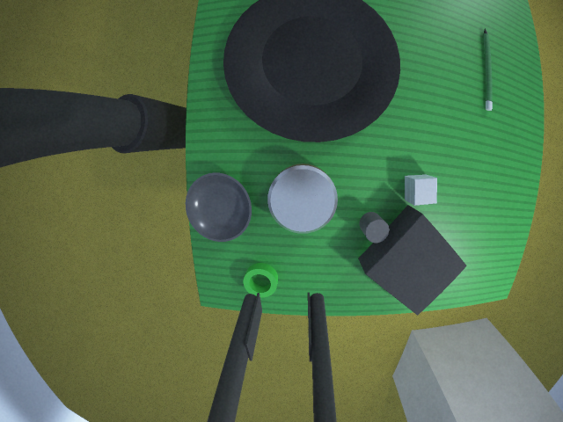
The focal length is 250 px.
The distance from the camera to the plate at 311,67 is 10.9 inches.
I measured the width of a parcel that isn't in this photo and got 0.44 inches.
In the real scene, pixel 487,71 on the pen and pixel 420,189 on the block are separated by 9.3 inches, point to point.
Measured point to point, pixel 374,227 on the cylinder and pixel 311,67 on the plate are 8.6 inches apart.
